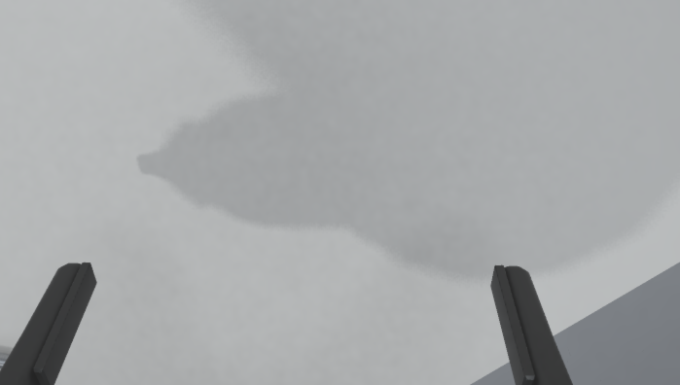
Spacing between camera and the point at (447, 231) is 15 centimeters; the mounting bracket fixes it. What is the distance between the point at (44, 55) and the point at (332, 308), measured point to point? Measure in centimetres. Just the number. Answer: 9
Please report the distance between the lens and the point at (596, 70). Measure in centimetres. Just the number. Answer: 12
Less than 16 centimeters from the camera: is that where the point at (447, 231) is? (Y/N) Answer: Y
